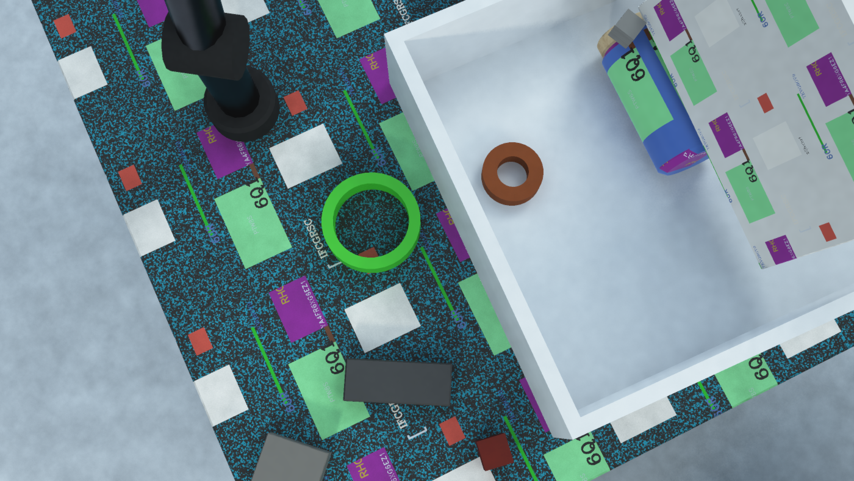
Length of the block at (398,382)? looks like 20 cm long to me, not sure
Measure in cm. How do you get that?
Distance ~ 84.2 cm
Edge pixels: (344, 379), (451, 384)
Apparent size = sqrt((451 - 344)**2 + (384 - 379)**2) = 107 px
Focal length ~ 880 px
Actual size = distance * apparent size / focal length = 84.2 * 107 / 880 = 10.2 cm
